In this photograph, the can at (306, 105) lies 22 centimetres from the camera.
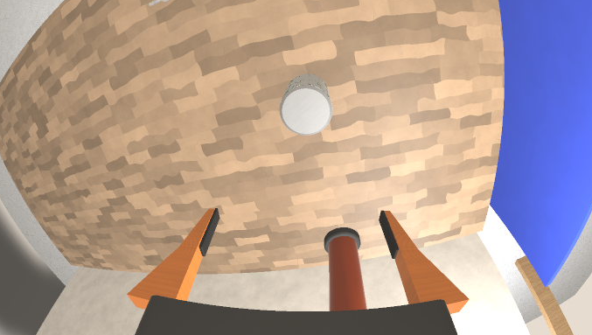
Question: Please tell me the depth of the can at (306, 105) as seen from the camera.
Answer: 22 centimetres

